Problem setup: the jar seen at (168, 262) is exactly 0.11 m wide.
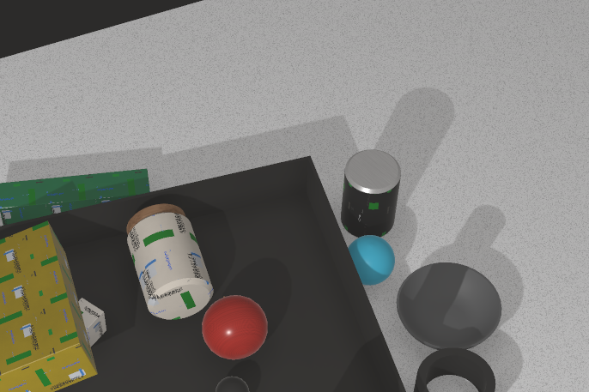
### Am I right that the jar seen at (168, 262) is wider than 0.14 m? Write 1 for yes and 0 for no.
0

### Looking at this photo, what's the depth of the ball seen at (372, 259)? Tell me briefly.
The camera sees the ball seen at (372, 259) at a depth of 2.54 m.

